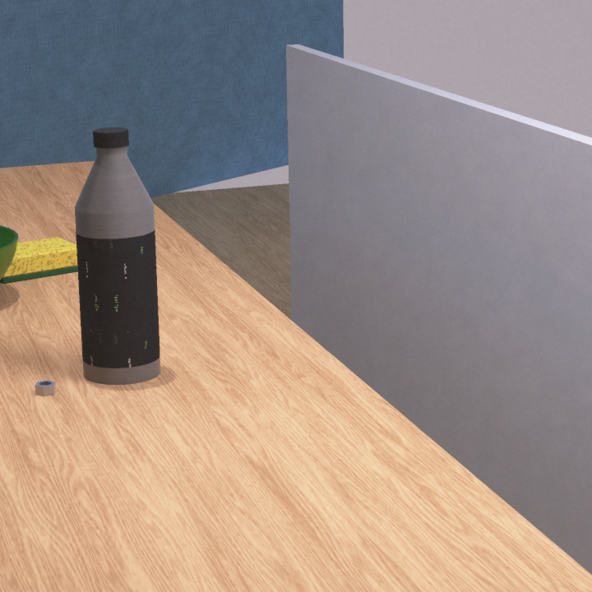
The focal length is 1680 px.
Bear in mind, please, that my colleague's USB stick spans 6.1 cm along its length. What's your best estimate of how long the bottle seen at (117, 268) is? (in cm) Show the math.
Distance from the camera ≈ 141.8 cm
Edge pixels: (110, 127), (122, 384)
Apparent size = sqrt((122 - 110)^2 + (384 - 127)^2) = 257 px
Real size = distance from the camera * apparent size / focal length = 141.8 * 257 / 1680 = 21.7 cm
